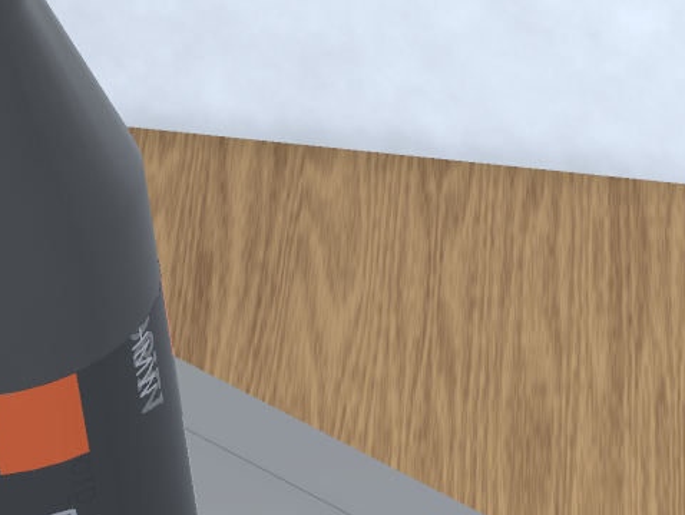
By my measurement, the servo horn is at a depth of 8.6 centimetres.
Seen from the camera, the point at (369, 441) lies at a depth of 350.3 centimetres.
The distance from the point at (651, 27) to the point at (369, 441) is 44.7 centimetres.
